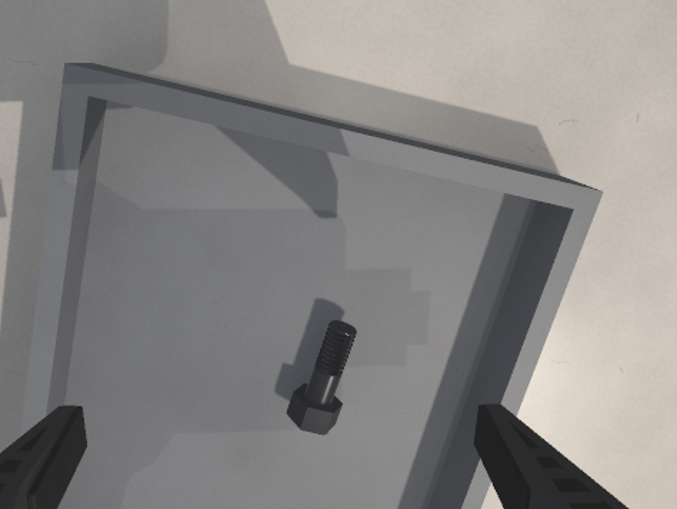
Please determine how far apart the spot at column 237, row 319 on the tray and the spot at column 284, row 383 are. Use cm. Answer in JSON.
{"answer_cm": 2.4}
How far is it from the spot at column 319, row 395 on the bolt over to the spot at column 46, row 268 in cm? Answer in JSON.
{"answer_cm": 7.5}
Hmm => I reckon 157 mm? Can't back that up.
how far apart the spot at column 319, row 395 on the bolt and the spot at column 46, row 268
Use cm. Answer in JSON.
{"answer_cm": 7.5}
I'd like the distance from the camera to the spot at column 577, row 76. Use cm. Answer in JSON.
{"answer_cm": 15.7}
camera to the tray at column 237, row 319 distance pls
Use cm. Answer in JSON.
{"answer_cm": 16.2}
